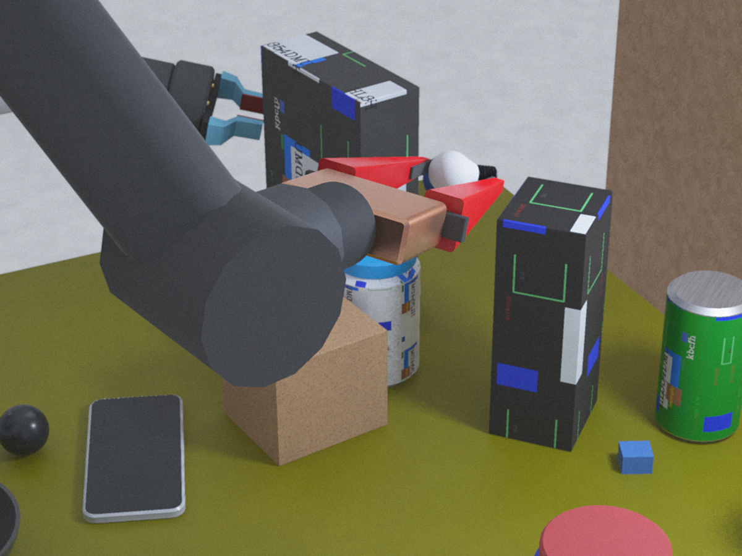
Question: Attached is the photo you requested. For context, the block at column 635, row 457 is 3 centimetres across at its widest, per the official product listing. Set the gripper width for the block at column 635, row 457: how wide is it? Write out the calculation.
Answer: True size = 3.0 cm, as given
Answer: 3.0 cm
